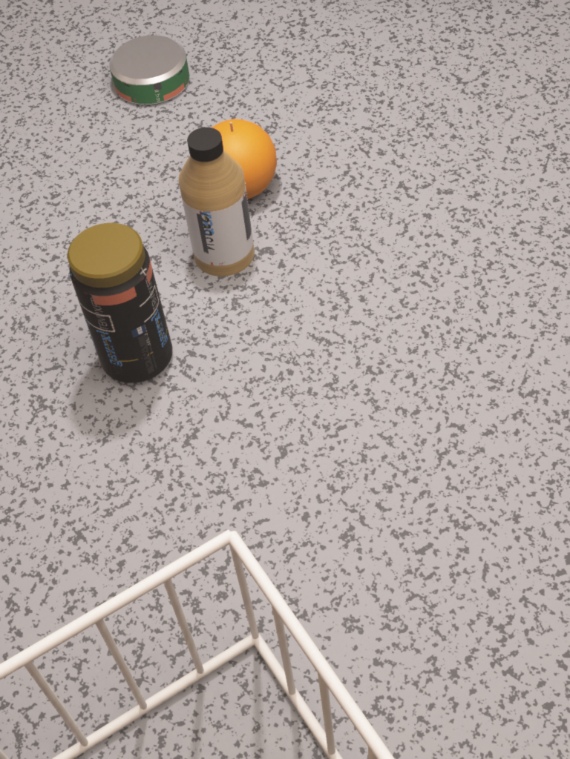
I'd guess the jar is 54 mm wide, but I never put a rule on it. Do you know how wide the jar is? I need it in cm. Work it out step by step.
Depth ≈ 86.9 cm
Edges: (84, 314), (157, 290)
Size in pixels = √((157 - 84)² + (314 - 290)²) = 77 px
Focal length ≈ 1060 px
Physical size = depth · size in pixels / focal length = 86.9 · 77 / 1060 = 6.3 cm
